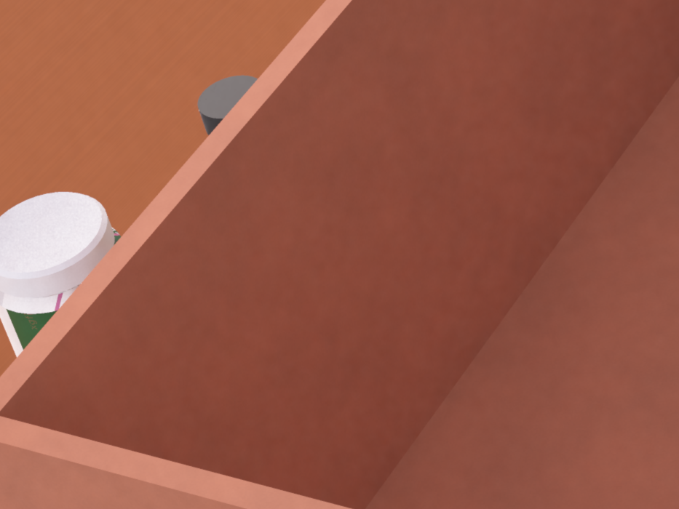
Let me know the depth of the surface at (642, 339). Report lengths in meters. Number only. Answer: 1.33
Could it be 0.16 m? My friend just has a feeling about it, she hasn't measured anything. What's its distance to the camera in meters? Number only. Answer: 1.33
